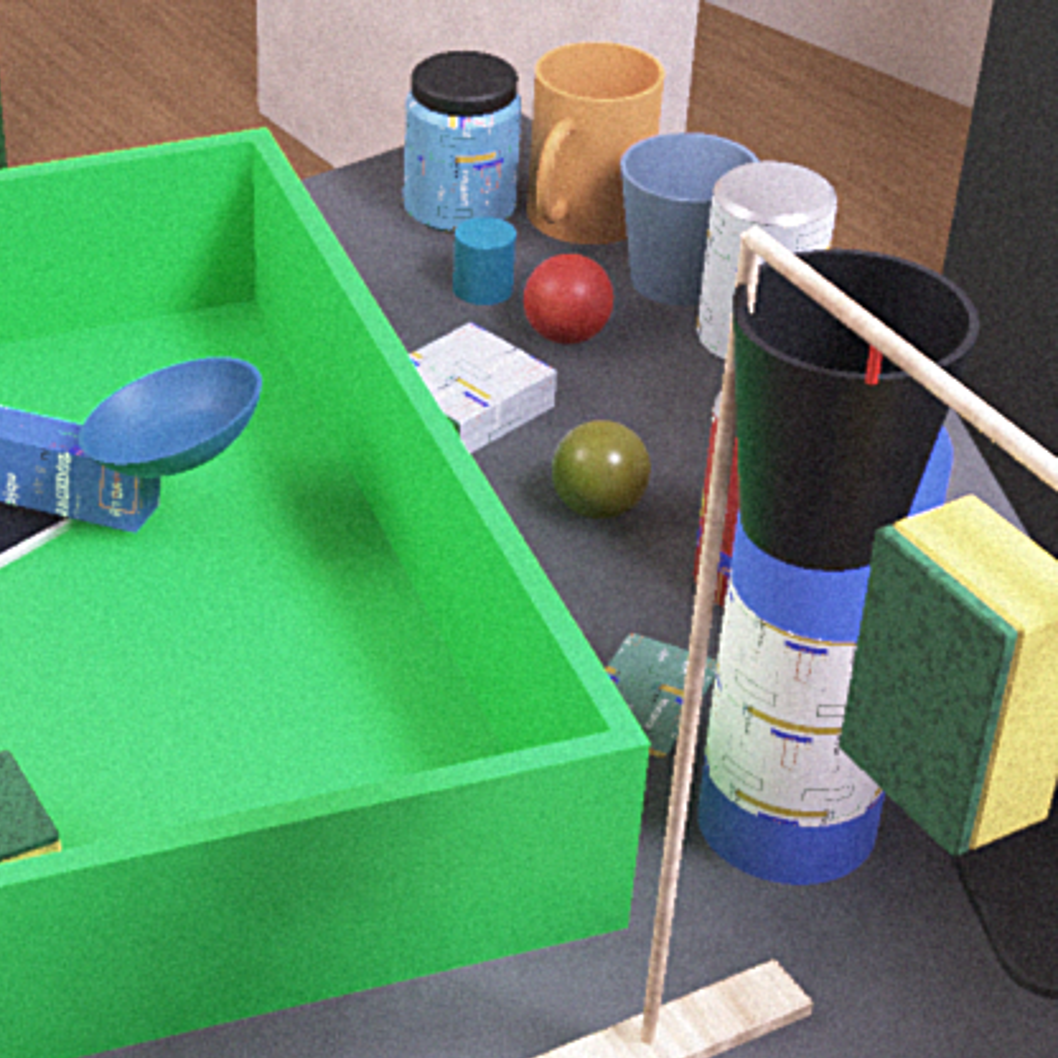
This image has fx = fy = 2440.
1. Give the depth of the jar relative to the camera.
~1614 millimeters
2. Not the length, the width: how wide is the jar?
~75 millimeters
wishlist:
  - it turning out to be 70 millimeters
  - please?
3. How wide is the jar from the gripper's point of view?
~75 millimeters
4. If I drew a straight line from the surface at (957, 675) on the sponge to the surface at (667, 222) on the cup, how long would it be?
~849 millimeters
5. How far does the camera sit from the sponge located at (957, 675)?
~739 millimeters
